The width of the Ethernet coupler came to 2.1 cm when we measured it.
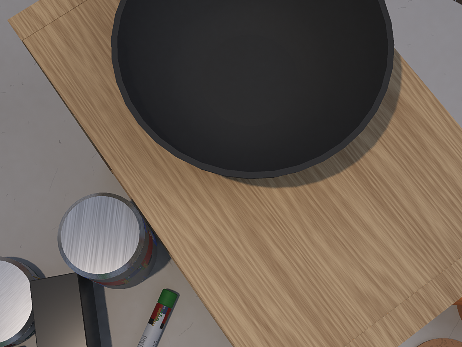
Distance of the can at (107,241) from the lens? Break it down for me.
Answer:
Actual size ≈ 7.2 cm
Opposite edges: (89, 279), (128, 201)
Apparent size = √((128 − 89)² + (279 − 201)²) = 87 px
Focal length ≈ 670 px
Distance = focal length × actual size / apparent size = 670 × 7.2 / 87 = 55.4 cm
